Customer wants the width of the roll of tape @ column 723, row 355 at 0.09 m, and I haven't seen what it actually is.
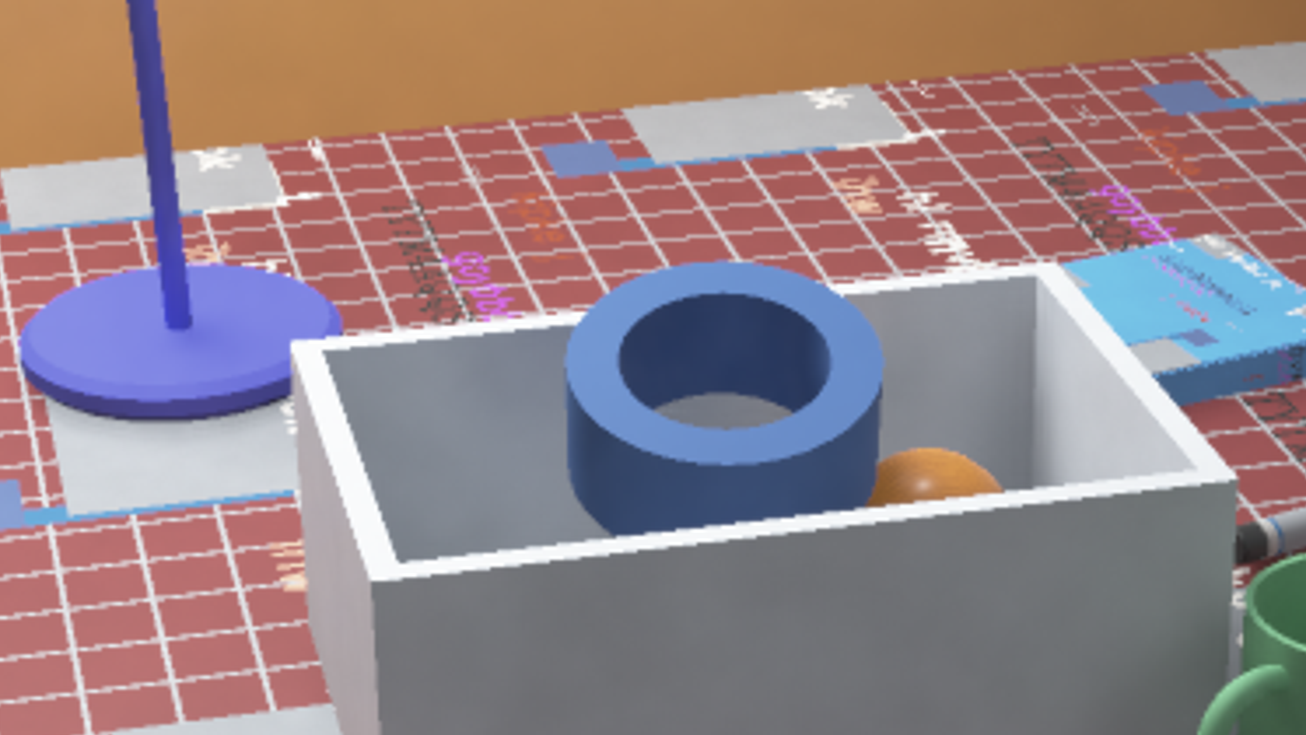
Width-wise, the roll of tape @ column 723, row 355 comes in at 0.11 m.
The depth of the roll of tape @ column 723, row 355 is 1.36 m.
